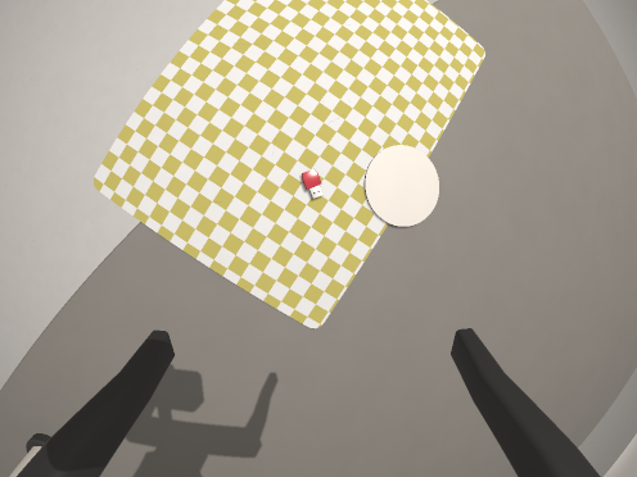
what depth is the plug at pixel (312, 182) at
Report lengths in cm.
35.5

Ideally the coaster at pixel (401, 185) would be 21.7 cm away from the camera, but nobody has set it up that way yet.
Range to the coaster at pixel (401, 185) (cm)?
37.7

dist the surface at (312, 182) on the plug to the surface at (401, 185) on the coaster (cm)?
10.6

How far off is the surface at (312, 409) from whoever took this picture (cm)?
39.1

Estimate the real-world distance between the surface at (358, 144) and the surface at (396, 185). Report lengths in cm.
6.4

